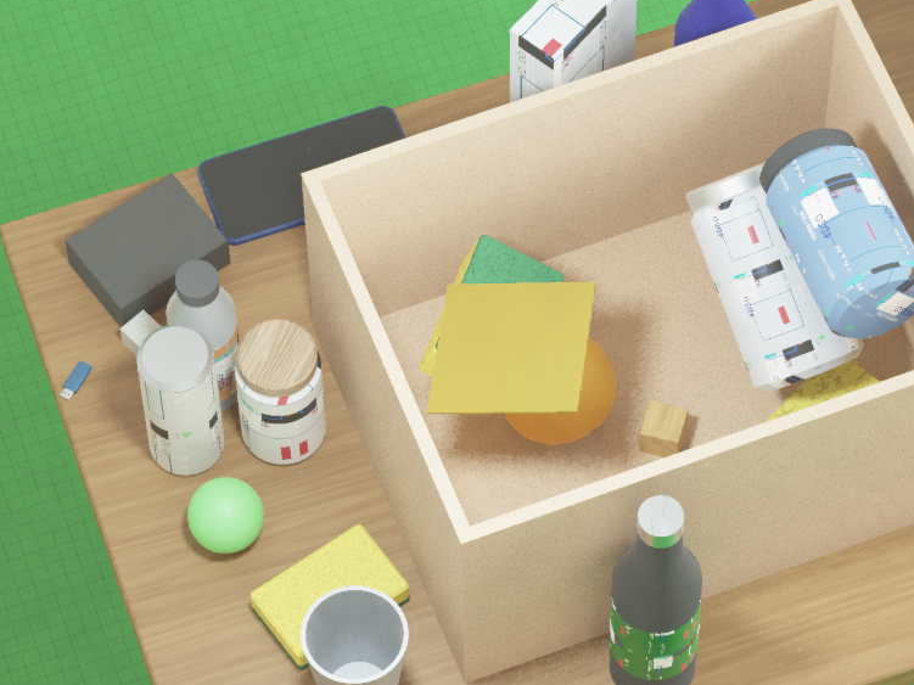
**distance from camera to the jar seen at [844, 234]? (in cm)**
323

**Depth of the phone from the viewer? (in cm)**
351

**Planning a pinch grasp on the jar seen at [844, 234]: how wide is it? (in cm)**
8

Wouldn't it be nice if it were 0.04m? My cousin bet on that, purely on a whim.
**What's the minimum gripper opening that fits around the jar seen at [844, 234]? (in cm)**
8

